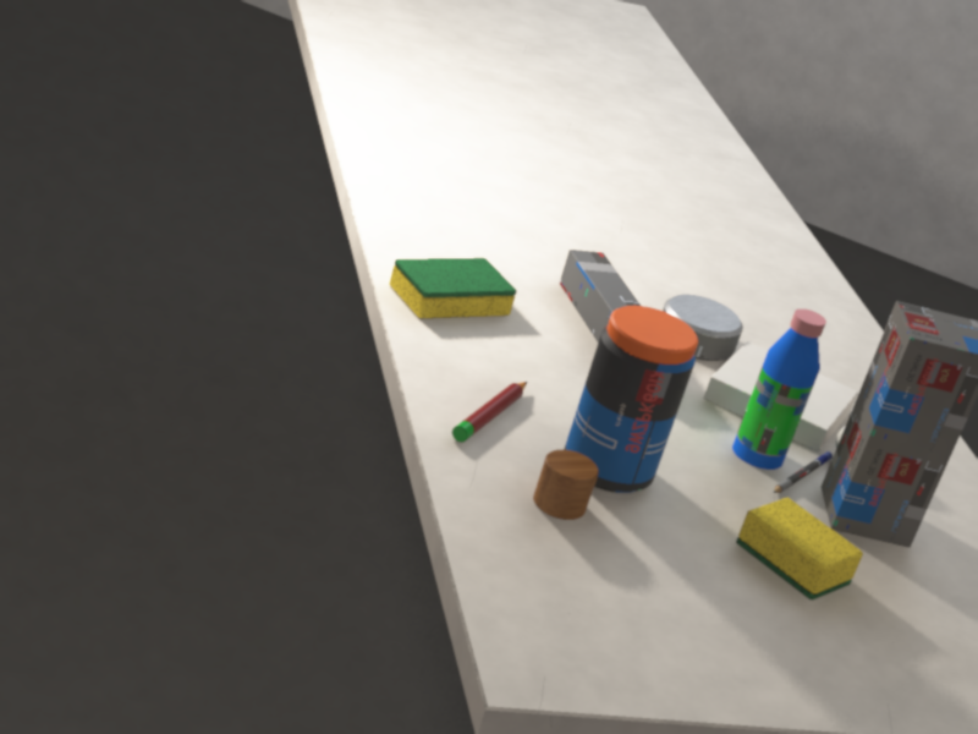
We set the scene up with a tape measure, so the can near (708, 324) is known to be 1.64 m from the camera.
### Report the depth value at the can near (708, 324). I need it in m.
1.64 m

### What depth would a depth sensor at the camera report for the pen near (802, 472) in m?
About 1.49 m

